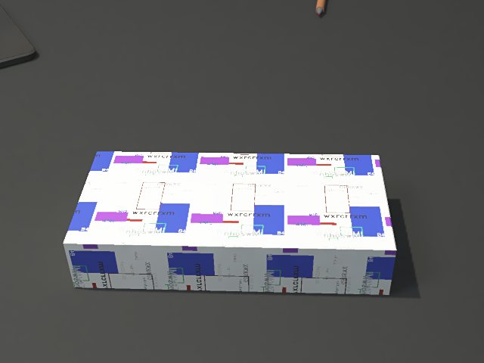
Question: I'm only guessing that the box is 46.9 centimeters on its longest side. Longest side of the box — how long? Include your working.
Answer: Depth ≈ 37.6 cm
Endpoints: (72, 217), (391, 225)
Size in pixels = √((391 - 72)² + (225 - 217)²) = 319 px
Focal length ≈ 680 px
Actual size = depth × size in pixels / focal length = 37.6 × 319 / 680 = 17.6 cm
